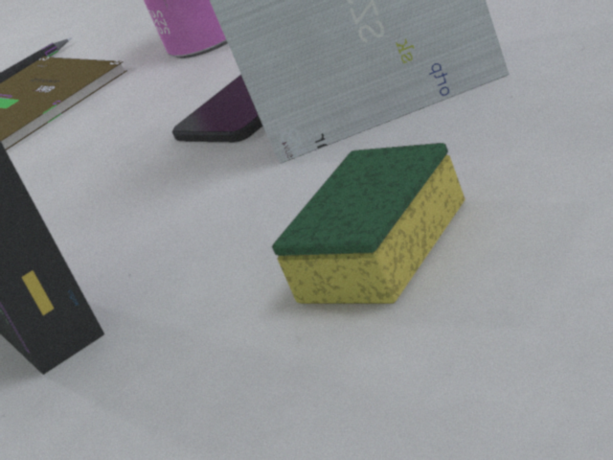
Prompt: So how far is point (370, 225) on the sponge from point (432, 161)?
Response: Approximately 57 millimeters.

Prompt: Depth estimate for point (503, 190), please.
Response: The depth is 634 millimeters.

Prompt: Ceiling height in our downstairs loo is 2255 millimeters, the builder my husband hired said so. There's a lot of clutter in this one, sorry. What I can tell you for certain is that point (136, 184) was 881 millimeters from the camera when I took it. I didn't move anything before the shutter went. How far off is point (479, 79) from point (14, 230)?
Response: I get 318 millimeters.

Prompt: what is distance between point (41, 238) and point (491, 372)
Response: It comes to 264 millimeters.

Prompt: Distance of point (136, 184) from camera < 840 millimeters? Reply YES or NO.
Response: NO

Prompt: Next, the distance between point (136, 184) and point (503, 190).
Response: 303 millimeters

